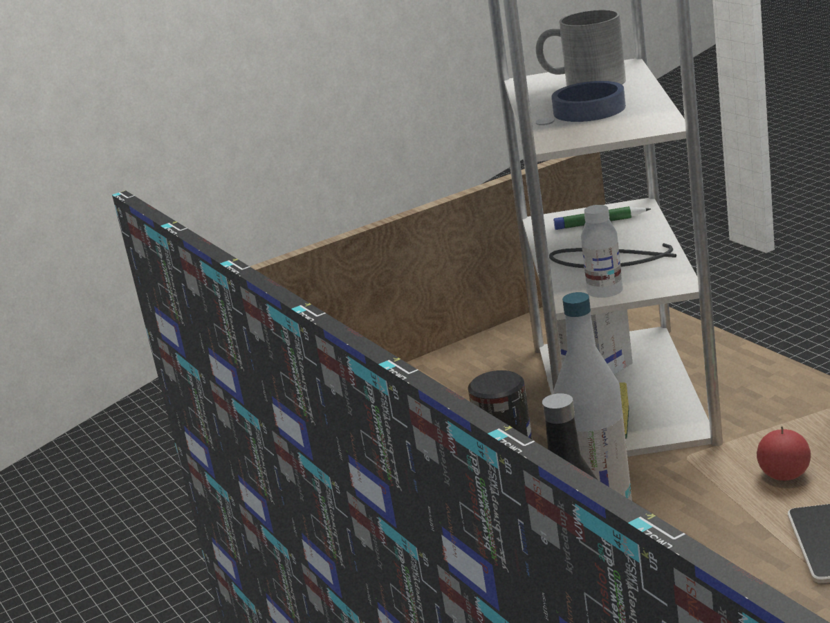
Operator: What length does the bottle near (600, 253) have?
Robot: 0.12 m
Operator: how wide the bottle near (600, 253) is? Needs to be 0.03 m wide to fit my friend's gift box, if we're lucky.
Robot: 0.04 m
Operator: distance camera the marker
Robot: 2.04 m
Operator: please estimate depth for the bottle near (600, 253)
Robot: 1.8 m
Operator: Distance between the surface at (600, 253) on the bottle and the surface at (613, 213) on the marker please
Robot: 0.26 m
